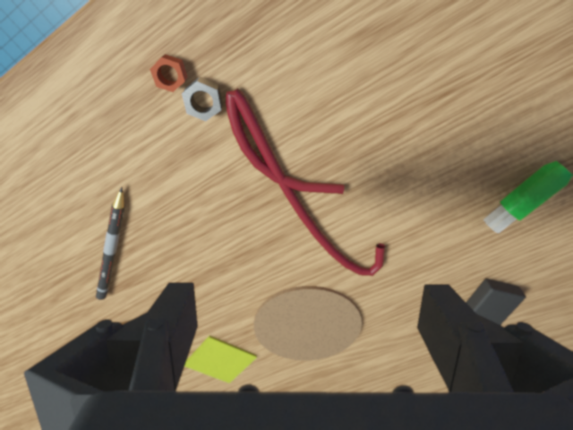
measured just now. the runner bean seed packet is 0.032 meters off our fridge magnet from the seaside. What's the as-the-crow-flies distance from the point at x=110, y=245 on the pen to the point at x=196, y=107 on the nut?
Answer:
~0.121 meters
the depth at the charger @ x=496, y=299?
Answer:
~0.294 meters
